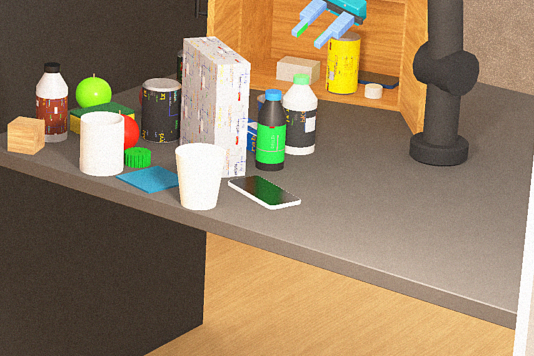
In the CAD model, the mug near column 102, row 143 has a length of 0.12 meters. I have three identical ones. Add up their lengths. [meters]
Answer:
0.36 meters
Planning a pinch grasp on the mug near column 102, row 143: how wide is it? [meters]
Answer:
Roughly 0.07 meters
